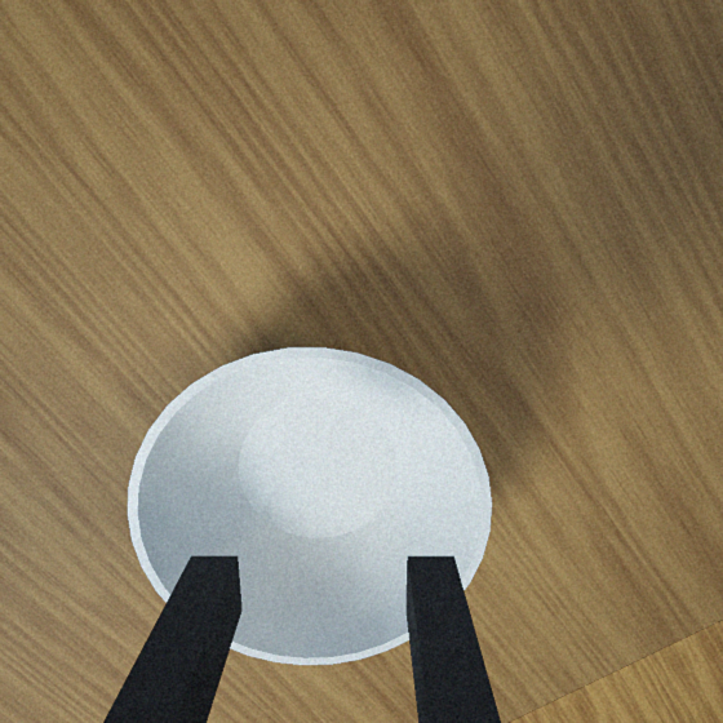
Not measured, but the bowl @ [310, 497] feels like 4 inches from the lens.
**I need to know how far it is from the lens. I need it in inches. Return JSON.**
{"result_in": 7.5}

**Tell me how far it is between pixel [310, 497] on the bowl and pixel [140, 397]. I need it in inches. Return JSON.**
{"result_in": 3}

